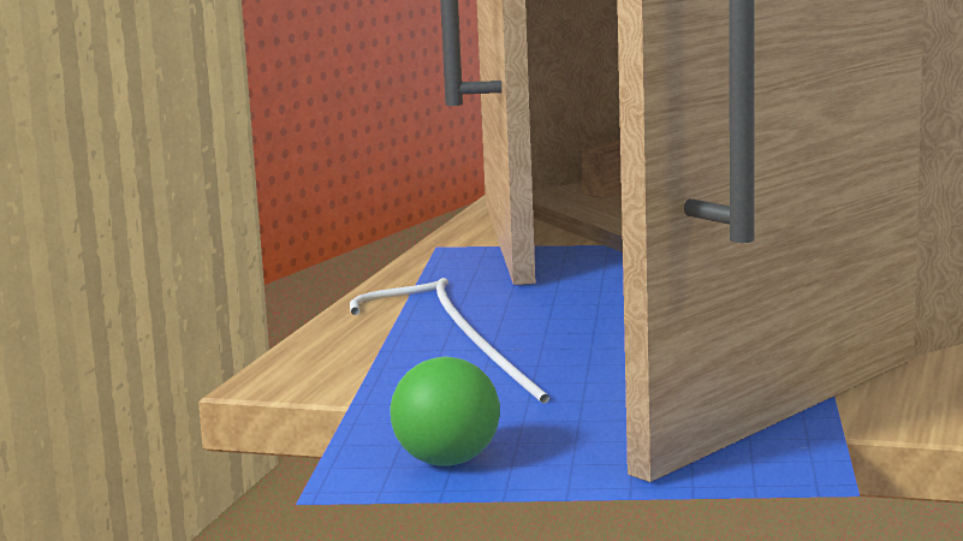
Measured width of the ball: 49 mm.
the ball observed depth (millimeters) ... 753
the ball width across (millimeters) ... 49
